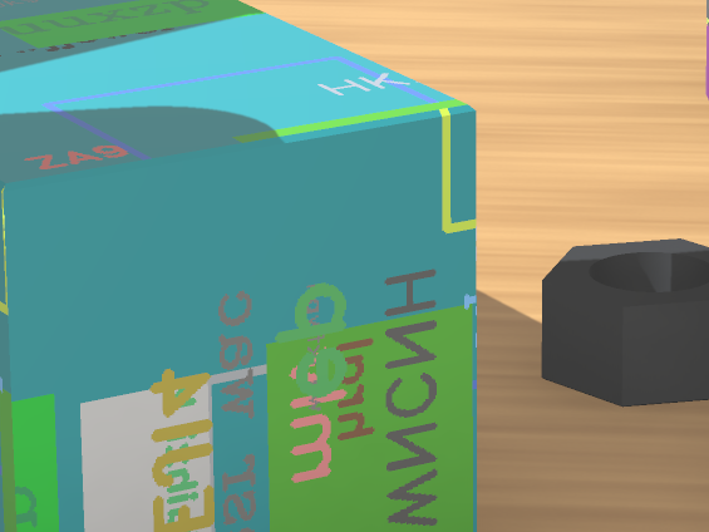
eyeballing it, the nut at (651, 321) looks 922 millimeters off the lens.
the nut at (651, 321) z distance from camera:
666 millimeters.
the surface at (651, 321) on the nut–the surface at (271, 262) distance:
117 millimeters.
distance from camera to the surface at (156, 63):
597 millimeters.
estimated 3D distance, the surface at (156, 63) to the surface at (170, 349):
54 millimeters.
